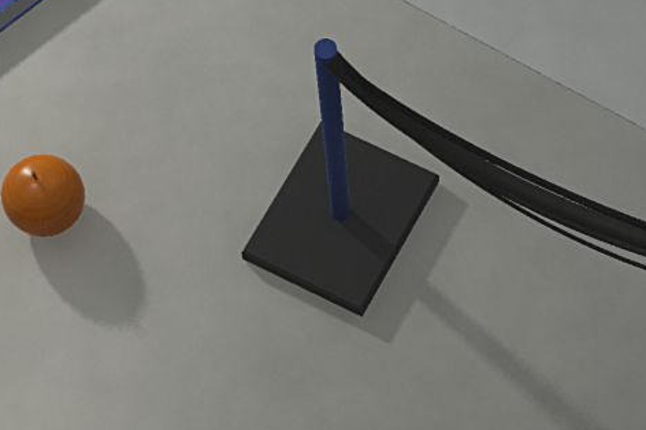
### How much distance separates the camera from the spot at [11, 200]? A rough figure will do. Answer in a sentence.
The camera depth at the spot at [11, 200] is 131 centimeters.

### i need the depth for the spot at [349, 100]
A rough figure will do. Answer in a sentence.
Measured from the camera, the spot at [349, 100] is 138 centimeters away.

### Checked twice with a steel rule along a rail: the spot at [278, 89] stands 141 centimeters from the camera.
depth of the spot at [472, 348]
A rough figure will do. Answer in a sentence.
The distance between the lens and the spot at [472, 348] is 131 centimeters.

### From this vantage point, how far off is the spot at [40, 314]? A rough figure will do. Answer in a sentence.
Measured from the camera, the spot at [40, 314] is 134 centimeters away.

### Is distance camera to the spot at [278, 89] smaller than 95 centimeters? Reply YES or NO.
NO

